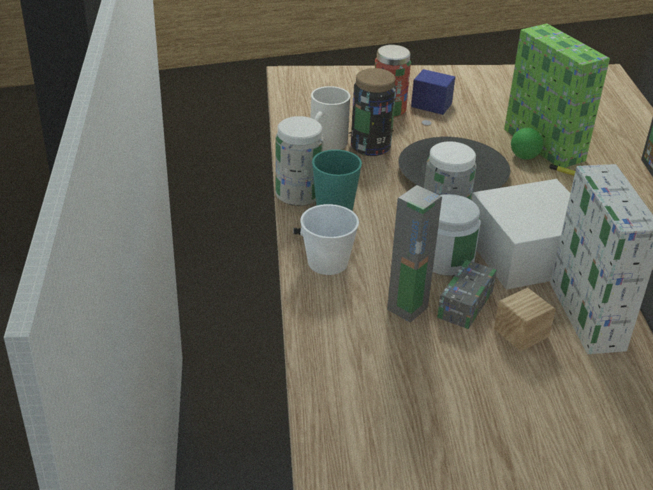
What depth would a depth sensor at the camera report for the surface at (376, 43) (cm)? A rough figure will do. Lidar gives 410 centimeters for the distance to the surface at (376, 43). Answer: 410 centimeters
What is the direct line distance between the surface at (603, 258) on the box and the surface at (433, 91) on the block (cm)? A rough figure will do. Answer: 69 centimeters
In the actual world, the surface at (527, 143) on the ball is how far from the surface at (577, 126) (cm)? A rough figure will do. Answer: 9 centimeters
